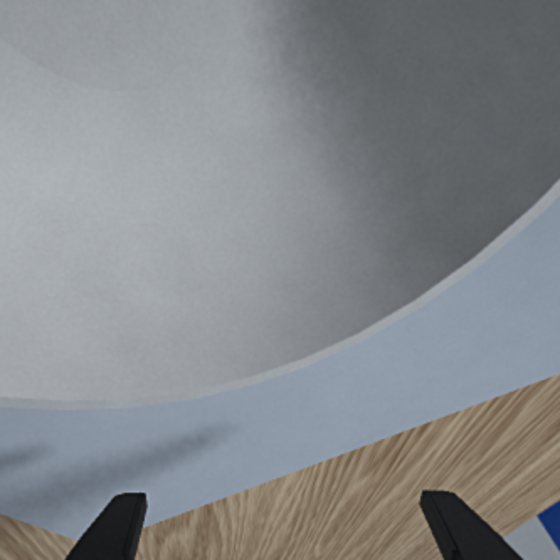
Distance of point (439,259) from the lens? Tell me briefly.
The distance between the lens and point (439,259) is 8.6 cm.
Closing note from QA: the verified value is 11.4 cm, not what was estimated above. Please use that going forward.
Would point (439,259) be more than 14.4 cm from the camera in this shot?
no
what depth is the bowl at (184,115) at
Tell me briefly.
In camera coordinates, the bowl at (184,115) has a depth of 12.7 cm.
